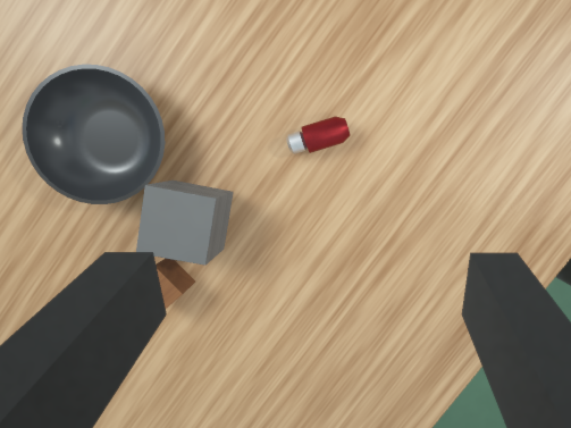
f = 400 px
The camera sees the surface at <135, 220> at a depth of 35.5 centimetres.
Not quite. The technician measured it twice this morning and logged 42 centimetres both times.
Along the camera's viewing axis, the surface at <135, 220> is 42 centimetres out.
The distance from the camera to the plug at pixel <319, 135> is 36 centimetres.
